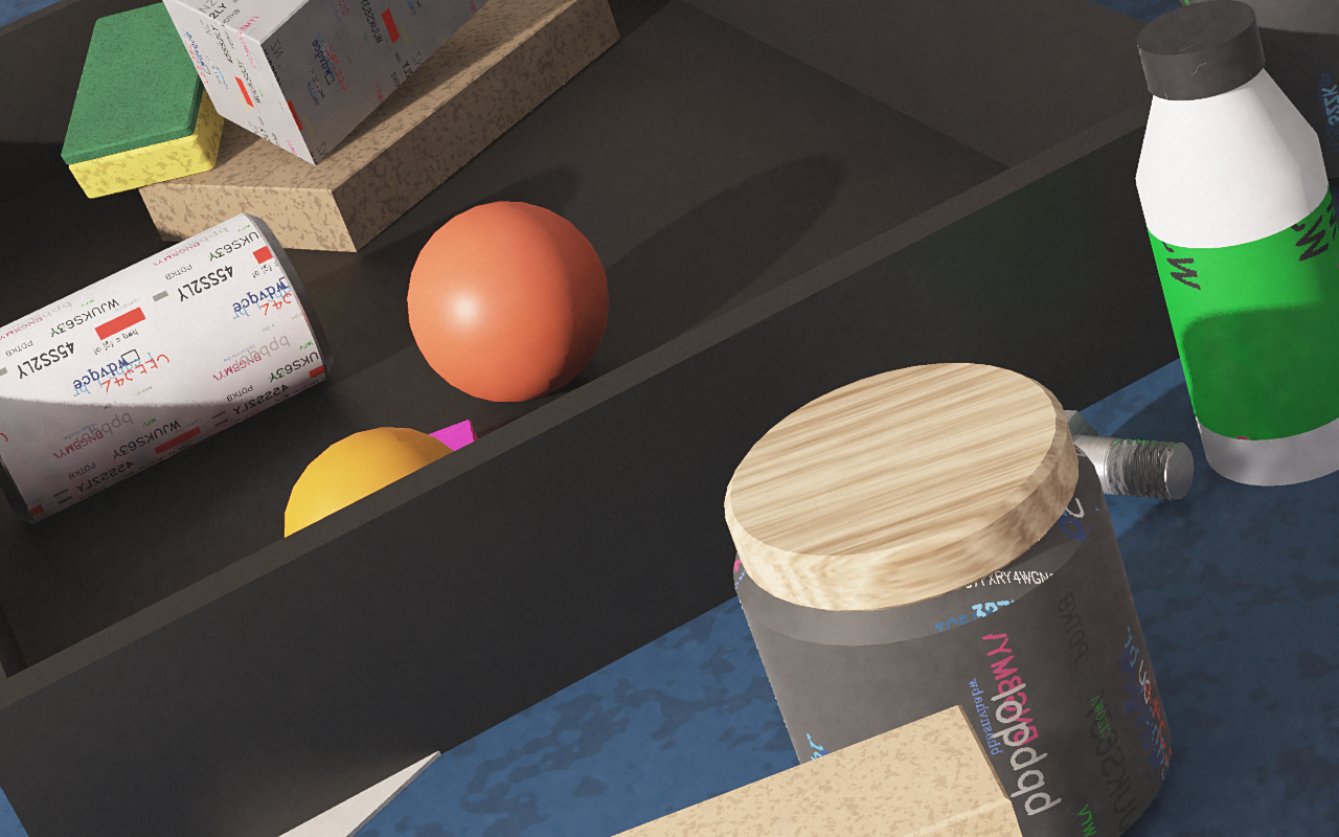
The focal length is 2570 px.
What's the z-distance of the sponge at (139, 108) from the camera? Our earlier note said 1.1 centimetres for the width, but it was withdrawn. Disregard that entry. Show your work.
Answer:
Actual size ≈ 5.9 cm
Edge pixels: (71, 115), (202, 82)
Size in pixels = √((202 - 71)² + (115 - 82)²) = 135 px
Distance = focal length · actual size / size in pixels = 2570 · 5.9 / 135 = 112.3 cm
